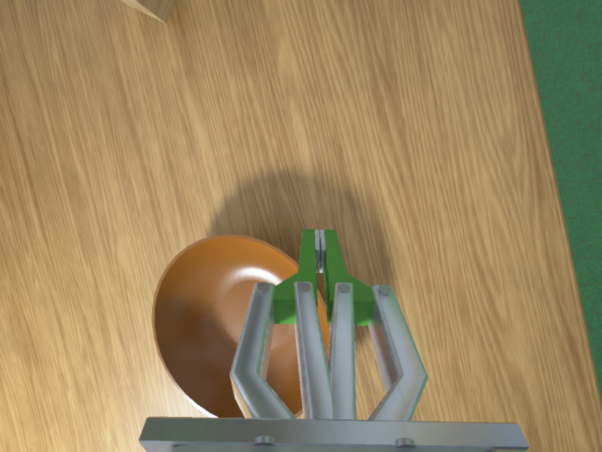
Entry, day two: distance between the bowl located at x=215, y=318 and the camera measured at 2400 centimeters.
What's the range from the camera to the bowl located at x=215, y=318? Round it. That 2400 centimeters doesn't fit this picture. I'd estimate 33 centimeters.
